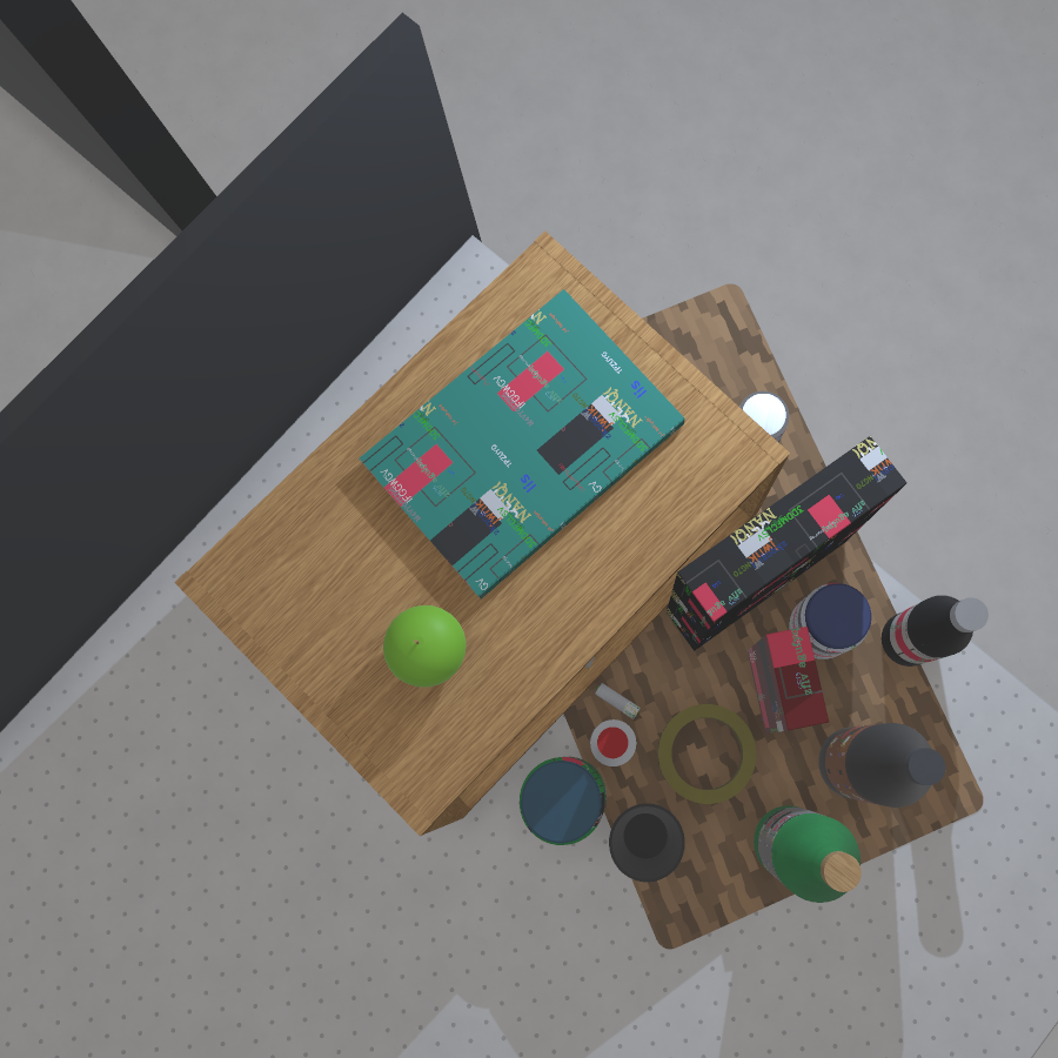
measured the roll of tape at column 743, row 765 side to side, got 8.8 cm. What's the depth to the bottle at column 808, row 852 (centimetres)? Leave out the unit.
82.6
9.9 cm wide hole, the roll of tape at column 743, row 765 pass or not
Yes.
